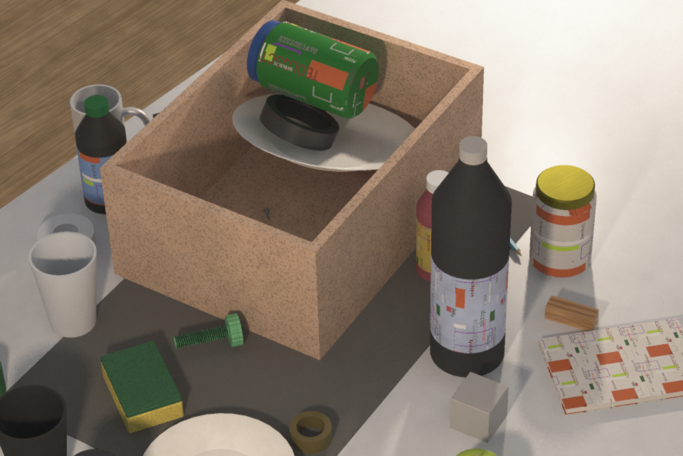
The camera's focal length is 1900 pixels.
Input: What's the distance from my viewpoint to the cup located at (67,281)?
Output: Approximately 2.2 m.
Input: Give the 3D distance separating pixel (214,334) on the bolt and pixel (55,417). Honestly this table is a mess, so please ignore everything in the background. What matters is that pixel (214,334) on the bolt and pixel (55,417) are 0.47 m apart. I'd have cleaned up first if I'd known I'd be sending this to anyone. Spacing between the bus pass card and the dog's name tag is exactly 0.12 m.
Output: I get 0.47 m.
